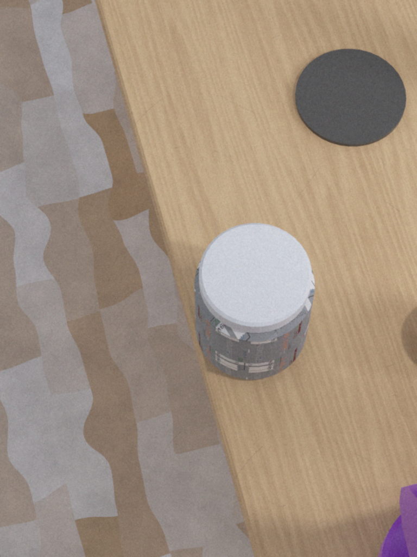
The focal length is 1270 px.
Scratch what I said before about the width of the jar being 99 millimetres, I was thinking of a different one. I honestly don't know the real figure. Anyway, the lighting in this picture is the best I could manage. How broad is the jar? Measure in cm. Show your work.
Depth ≈ 84.3 cm
Endpoints: (195, 301), (312, 301)
Size in pixels = 312 − 195 = 117 px
Actual size = depth × size in pixels ÷ focal length = 84.3 × 117 ÷ 1270 = 7.8 cm
